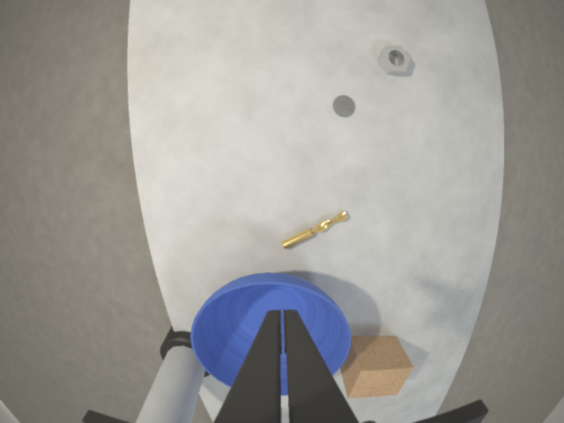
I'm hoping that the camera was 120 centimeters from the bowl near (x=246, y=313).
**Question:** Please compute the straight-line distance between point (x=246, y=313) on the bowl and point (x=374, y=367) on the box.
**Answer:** The vector from point (x=246, y=313) on the bowl to point (x=374, y=367) on the box has a length of 18.7 centimeters.

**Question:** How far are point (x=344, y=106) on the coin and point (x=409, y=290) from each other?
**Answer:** Measured in 3D, the distance from point (x=344, y=106) on the coin to point (x=409, y=290) is 26.3 centimeters.

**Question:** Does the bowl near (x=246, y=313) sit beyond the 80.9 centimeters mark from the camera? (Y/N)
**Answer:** N.

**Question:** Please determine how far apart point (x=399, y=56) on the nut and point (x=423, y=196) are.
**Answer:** Measured point to point, point (x=399, y=56) on the nut and point (x=423, y=196) are 17.4 centimeters apart.

